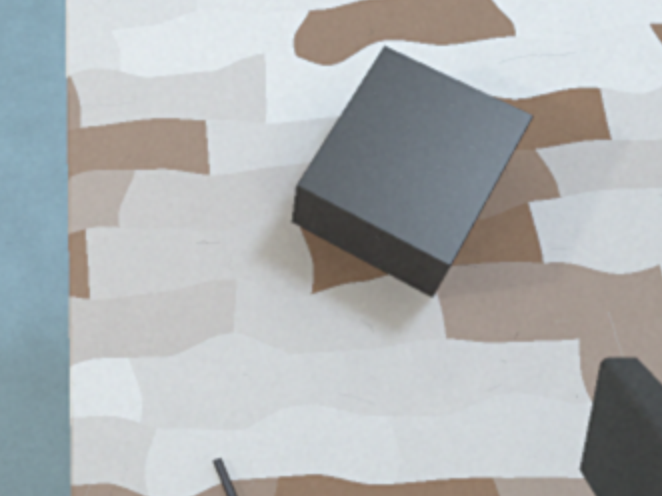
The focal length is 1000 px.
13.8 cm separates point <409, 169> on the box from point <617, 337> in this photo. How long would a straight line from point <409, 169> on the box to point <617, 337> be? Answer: 13.8 cm
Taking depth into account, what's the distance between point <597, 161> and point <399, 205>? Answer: 13.5 cm
